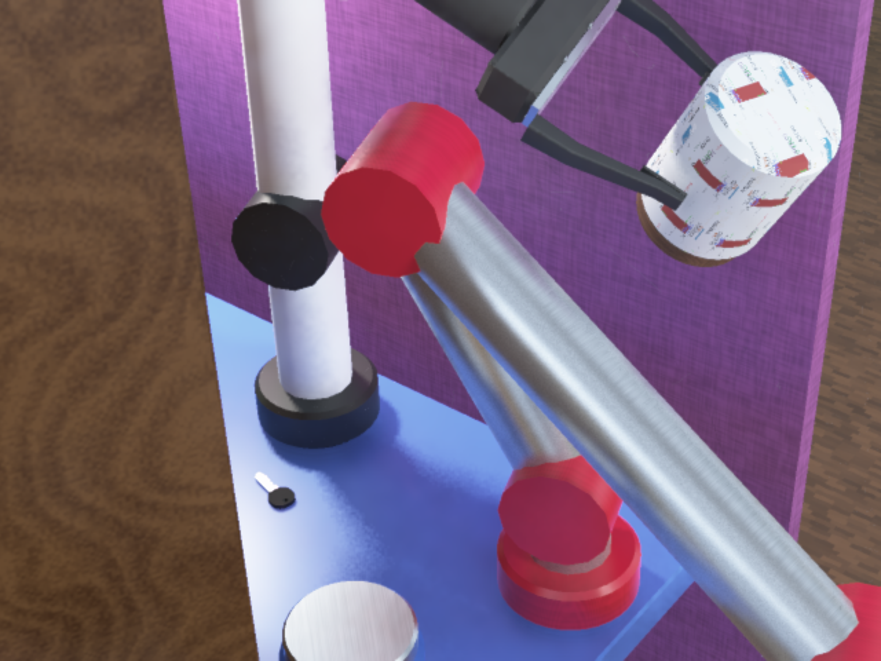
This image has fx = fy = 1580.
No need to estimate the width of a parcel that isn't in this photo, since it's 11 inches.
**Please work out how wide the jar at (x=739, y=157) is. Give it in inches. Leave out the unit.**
3.3

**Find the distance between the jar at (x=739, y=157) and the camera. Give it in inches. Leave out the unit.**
36

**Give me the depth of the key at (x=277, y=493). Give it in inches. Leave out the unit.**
45

